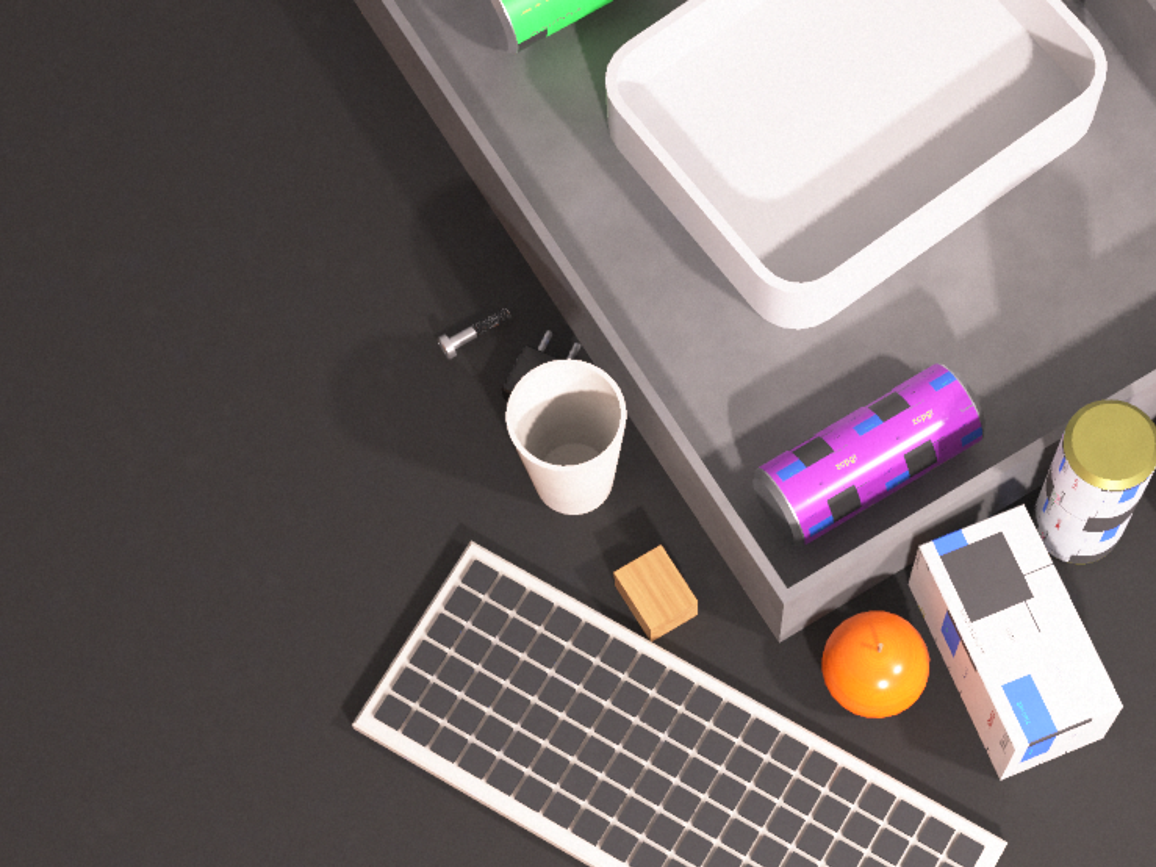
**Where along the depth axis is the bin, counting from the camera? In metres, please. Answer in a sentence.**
Relative to the camera, the bin sits at a depth of 1.55 meters.

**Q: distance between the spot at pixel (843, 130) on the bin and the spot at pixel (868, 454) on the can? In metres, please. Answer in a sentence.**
A straight line from the spot at pixel (843, 130) on the bin to the spot at pixel (868, 454) on the can would be 0.24 meters long.

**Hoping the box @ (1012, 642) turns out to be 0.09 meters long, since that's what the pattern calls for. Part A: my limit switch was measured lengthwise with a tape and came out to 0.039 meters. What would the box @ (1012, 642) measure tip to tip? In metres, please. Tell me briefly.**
Along its longest axis, the box @ (1012, 642) measures 0.14 meters.

